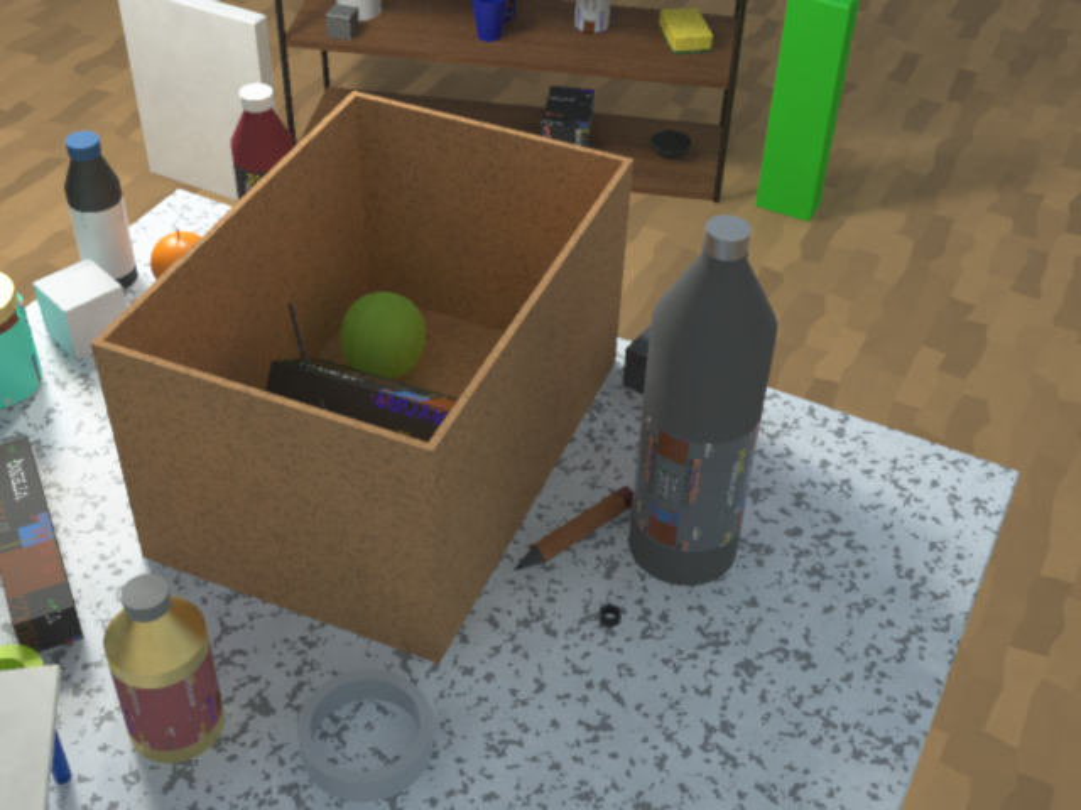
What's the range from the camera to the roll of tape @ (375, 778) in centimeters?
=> 93.6 cm
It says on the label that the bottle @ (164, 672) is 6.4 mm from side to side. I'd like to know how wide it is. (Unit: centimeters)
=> 6.4 mm can't be right. It looks like about 6.4 cm.
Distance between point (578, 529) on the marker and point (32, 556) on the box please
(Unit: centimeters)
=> 41.9 cm
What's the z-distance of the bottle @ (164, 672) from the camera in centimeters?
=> 90.3 cm
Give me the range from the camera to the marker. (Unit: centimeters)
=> 112.1 cm
